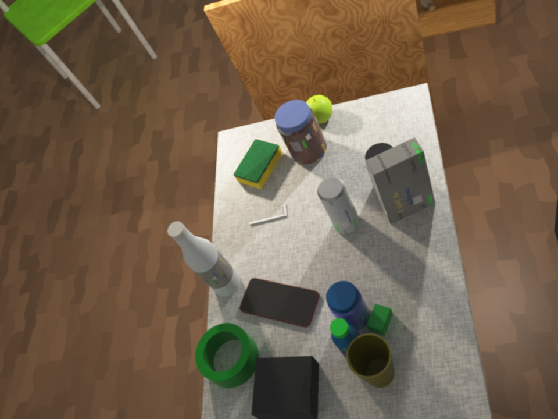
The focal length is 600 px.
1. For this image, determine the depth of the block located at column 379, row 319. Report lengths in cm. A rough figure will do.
105
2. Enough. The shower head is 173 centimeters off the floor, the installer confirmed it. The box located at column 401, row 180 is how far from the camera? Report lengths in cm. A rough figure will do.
107
